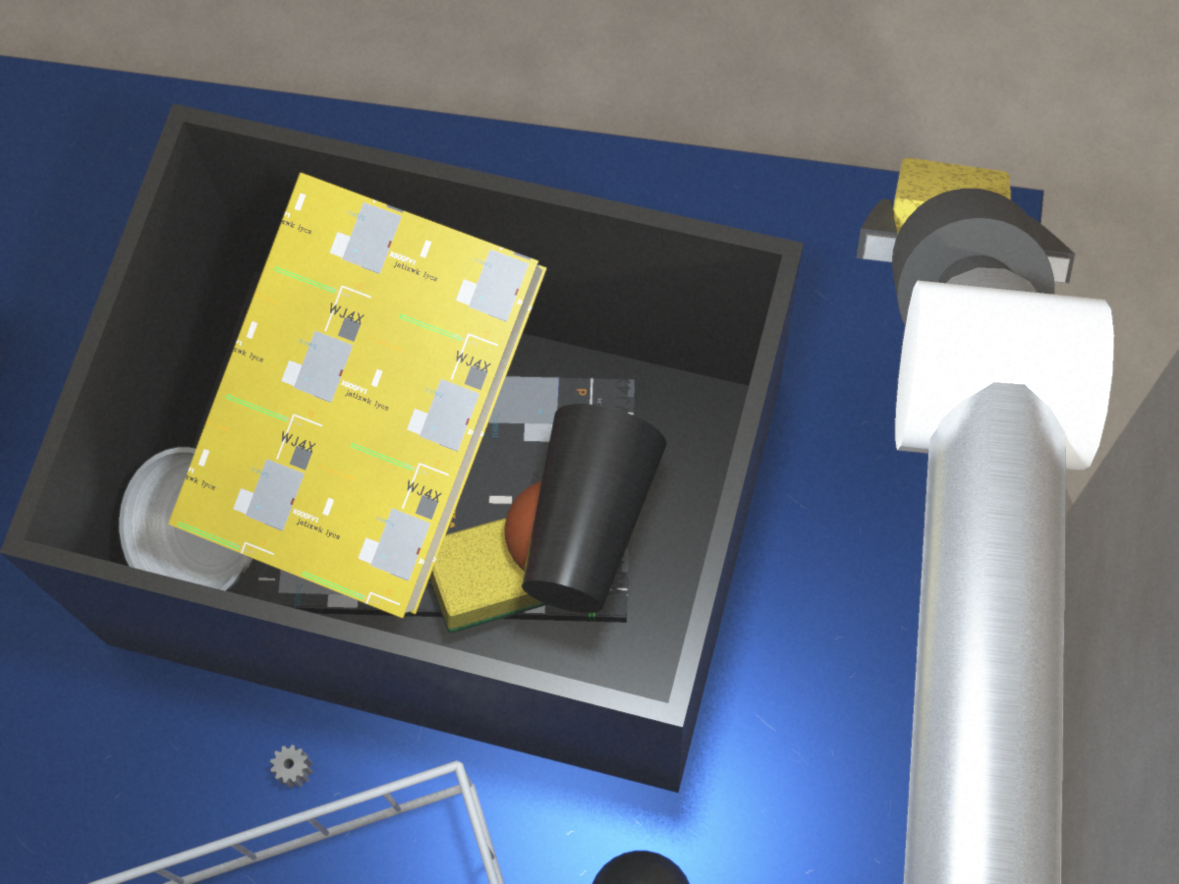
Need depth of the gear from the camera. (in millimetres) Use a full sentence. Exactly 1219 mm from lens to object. Along the camera's viewing axis, the gear is 1219 mm out.
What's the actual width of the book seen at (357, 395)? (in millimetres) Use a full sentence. The span of the book seen at (357, 395) from edge to edge is 154 mm.
